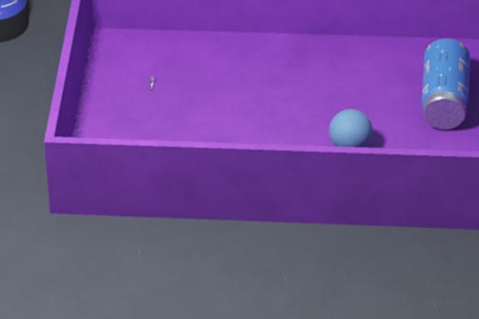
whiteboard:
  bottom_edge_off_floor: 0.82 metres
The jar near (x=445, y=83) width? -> 0.06 metres
